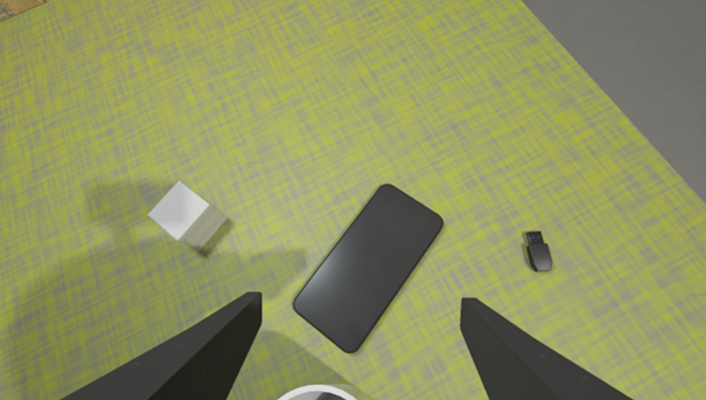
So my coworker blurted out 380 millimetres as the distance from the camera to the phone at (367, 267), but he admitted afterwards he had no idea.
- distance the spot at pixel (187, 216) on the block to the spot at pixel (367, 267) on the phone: 166 millimetres
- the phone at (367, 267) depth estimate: 345 millimetres
